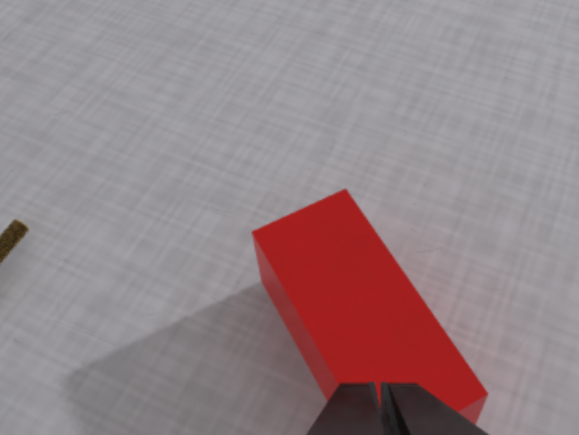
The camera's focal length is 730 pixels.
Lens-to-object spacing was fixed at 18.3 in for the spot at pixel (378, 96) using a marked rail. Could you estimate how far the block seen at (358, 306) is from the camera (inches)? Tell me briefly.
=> 12.9 in from the camera.
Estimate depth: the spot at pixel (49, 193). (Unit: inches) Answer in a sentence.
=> It's 17.3 in away.
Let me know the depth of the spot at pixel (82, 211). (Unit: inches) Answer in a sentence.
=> It's 16.9 in away.
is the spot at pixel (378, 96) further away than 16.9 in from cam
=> yes
